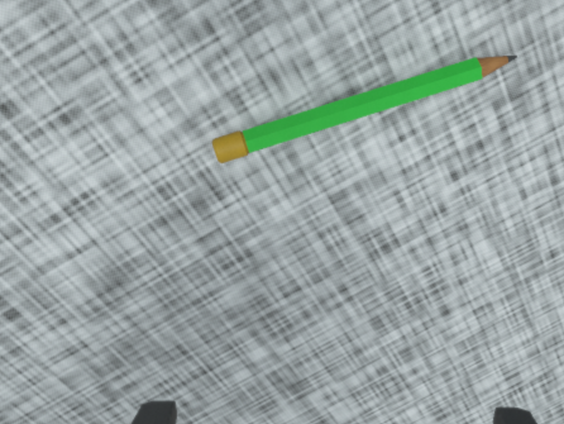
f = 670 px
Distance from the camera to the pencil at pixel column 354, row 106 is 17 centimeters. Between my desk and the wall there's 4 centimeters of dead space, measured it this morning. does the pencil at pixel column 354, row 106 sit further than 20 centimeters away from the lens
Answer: No
